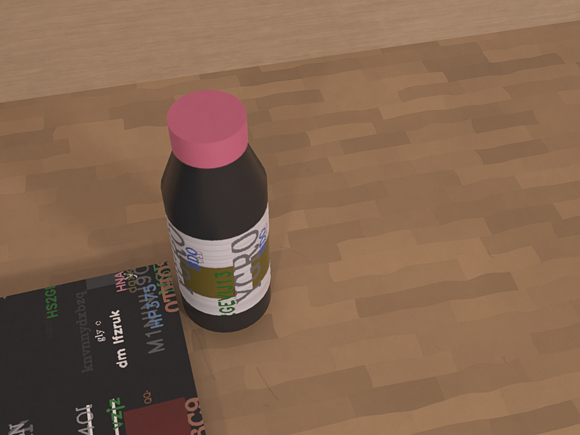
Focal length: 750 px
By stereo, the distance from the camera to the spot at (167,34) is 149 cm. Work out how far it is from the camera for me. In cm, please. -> 149 cm from the camera.
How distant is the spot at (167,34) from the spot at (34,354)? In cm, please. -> It comes to 128.8 cm.
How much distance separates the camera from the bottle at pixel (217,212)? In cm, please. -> 24.2 cm.
